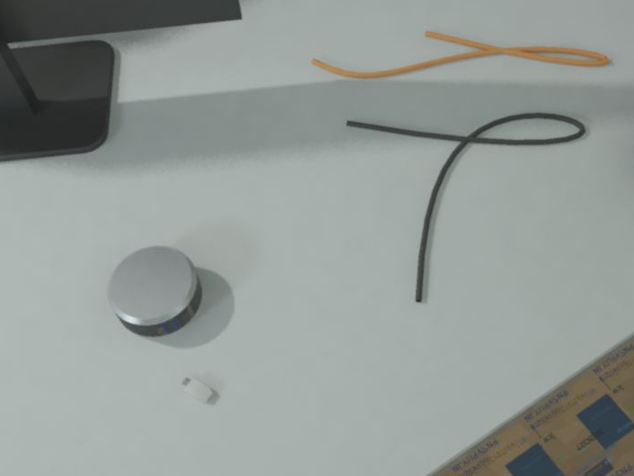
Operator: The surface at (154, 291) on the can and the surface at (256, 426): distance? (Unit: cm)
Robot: about 15.7 centimeters
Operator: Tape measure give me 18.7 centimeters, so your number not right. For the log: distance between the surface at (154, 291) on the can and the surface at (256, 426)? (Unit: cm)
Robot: 18.7 centimeters
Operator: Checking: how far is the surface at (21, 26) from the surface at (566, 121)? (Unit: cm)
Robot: about 69.6 centimeters
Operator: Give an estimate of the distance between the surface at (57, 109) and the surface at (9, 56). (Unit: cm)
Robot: about 9.9 centimeters
